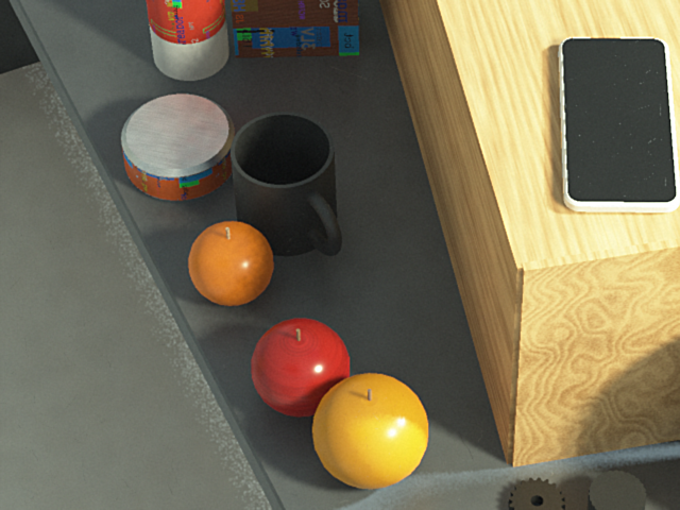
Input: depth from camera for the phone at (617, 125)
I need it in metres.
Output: 1.39 meters
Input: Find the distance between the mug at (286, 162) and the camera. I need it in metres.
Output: 1.64 meters
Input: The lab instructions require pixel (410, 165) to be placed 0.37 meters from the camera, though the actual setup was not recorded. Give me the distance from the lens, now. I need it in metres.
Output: 1.66 meters
